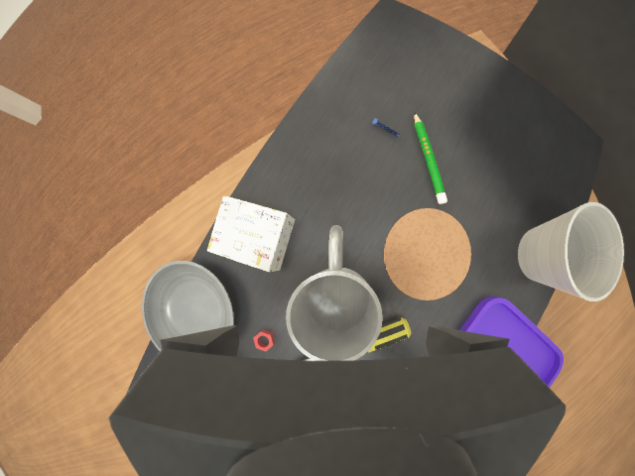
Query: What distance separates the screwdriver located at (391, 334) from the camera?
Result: 27.4 cm
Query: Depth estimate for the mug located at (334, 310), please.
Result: 29.9 cm
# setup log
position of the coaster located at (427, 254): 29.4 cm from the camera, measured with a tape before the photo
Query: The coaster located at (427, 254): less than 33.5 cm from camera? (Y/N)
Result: Y
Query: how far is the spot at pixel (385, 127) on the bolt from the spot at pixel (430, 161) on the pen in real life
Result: 6 cm
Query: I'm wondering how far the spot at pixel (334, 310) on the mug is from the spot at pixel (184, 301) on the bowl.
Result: 17 cm
